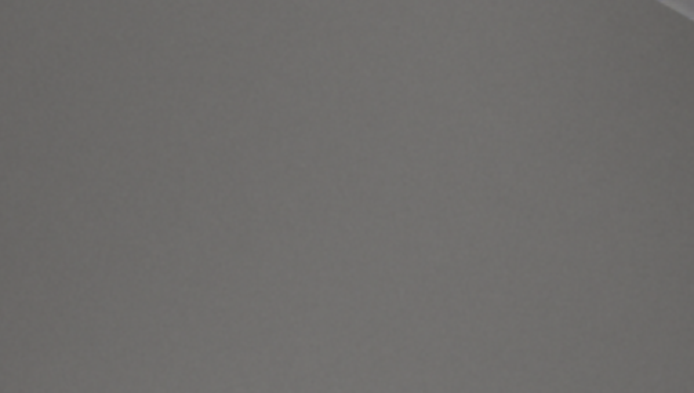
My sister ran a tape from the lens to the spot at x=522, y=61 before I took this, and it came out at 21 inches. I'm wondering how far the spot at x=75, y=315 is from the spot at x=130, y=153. approx. 2.1 inches
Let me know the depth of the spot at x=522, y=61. 21 inches
